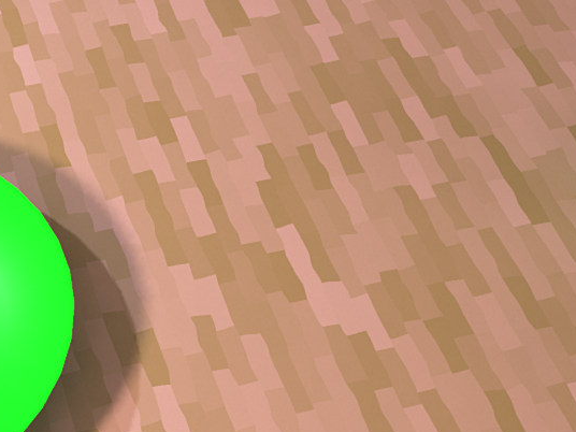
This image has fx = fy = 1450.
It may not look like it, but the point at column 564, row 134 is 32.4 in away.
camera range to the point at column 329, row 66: 33.2 in
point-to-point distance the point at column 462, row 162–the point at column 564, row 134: 2.5 in
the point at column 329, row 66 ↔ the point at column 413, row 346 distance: 7.9 in
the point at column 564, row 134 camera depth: 32.4 in
